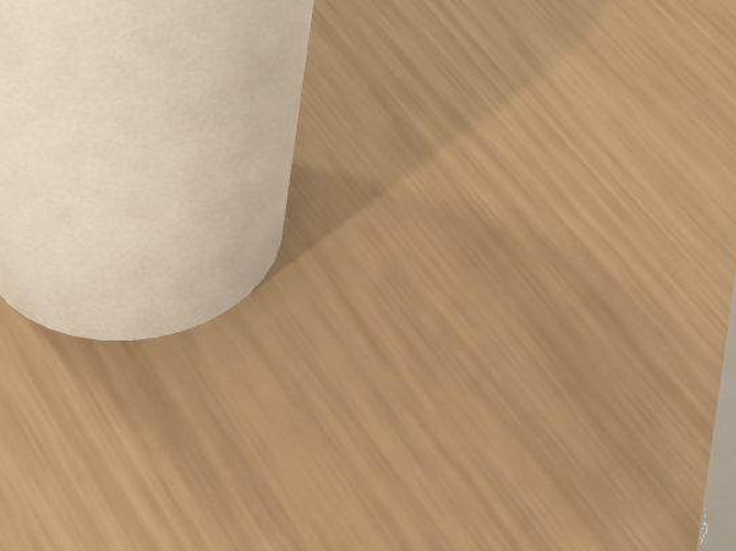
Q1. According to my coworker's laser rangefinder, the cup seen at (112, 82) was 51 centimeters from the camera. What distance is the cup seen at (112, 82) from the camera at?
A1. 51 centimeters.

